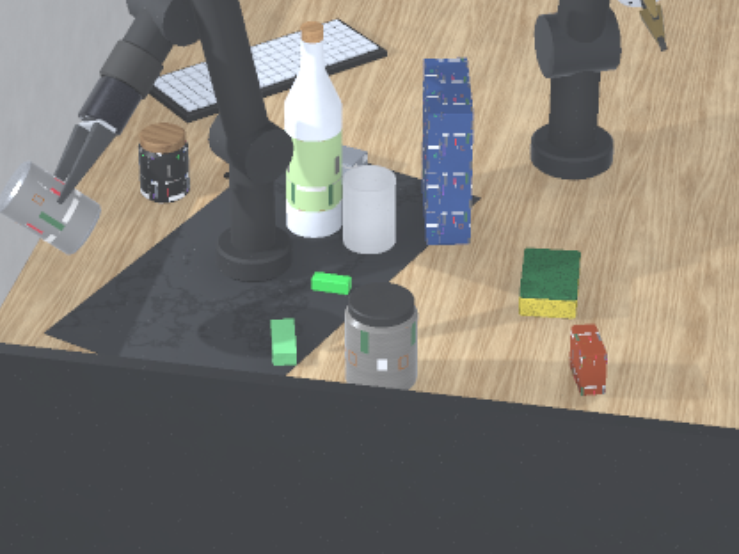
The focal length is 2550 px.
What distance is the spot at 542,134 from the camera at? Approx. 3.62 metres
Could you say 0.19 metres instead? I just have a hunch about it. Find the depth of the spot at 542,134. Approx. 3.62 metres
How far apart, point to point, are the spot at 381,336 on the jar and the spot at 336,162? Approx. 0.4 metres
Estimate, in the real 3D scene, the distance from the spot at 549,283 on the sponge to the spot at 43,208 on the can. Approx. 0.67 metres
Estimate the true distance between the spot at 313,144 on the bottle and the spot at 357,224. Approx. 0.12 metres
